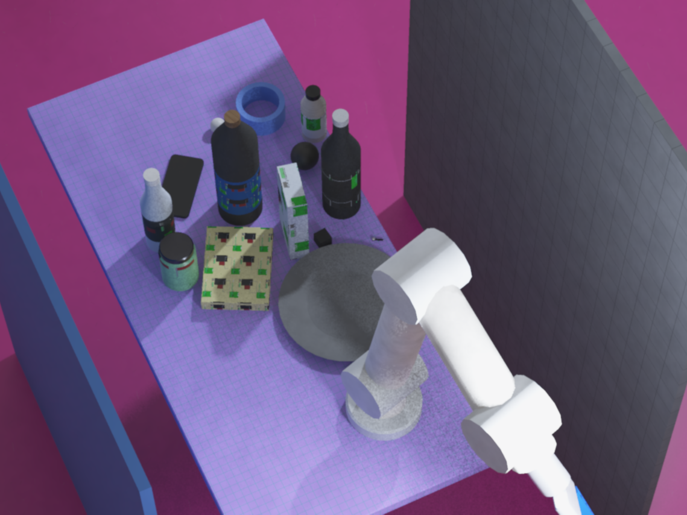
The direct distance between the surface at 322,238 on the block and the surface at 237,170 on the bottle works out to 24 cm.
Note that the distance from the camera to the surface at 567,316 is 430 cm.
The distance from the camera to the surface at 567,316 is 430 cm.
